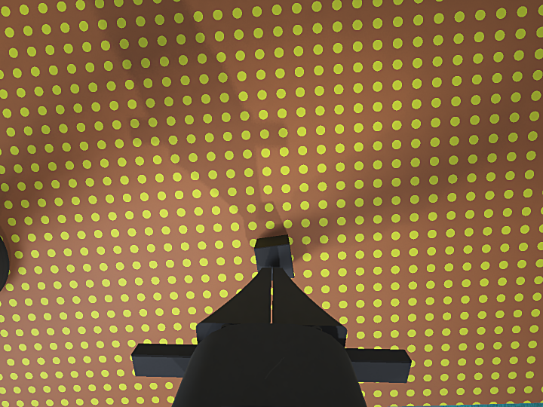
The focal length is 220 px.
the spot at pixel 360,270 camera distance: 186 millimetres
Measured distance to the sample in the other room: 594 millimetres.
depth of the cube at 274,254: 159 millimetres
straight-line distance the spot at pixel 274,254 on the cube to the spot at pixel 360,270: 81 millimetres
